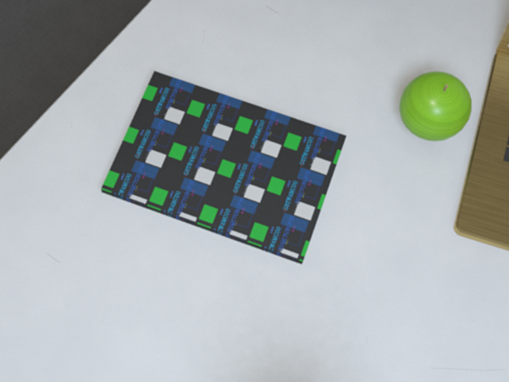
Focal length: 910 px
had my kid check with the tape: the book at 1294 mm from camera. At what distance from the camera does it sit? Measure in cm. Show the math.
Depth: about 129.4 cm (your figure)
No estimate is needed, so the answer is 129.4 cm.
